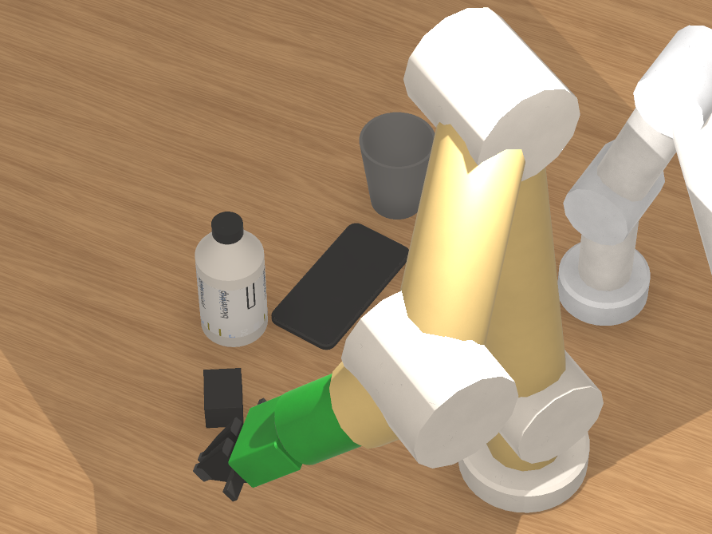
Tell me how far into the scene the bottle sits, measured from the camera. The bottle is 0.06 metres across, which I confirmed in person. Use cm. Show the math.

Actual size = 6.0 cm (from the question)
Opposite edges: (197, 281), (265, 276)
Size in the image = sqrt((265 - 197)^2 + (281 - 276)^2) = 68 px
Focal length: about 2360 px
Distance = focal length * actual size / size in the image = 2360 * 6.0 / 68 = 208.2 cm
